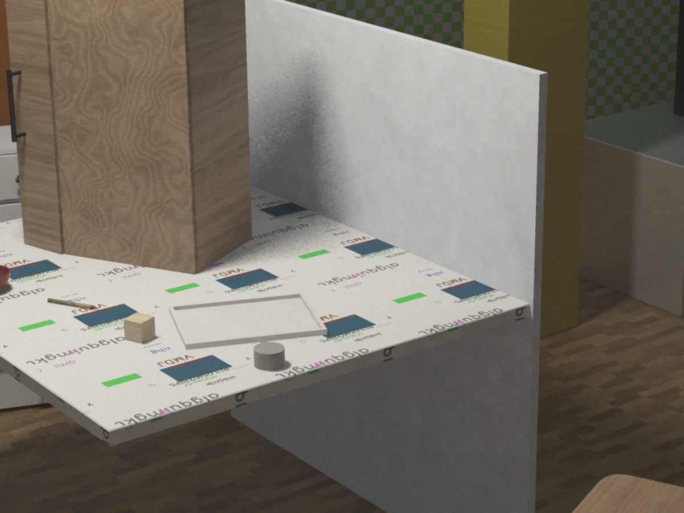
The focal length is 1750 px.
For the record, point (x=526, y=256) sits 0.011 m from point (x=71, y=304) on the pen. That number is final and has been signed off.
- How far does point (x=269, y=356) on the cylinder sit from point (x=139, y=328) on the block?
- It's about 0.28 m.
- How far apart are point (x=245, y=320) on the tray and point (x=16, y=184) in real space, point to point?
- They're about 1.32 m apart.
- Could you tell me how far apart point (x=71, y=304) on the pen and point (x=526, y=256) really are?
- 0.011 m can't be right. It looks like about 0.89 m.
